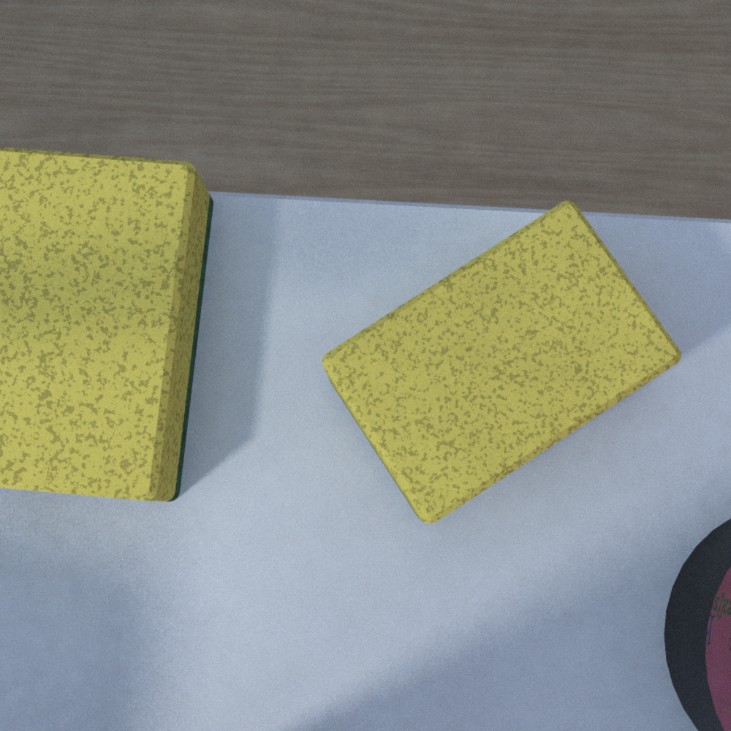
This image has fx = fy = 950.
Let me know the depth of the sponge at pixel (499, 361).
28 cm
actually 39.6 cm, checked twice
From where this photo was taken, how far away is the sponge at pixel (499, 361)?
39.6 cm
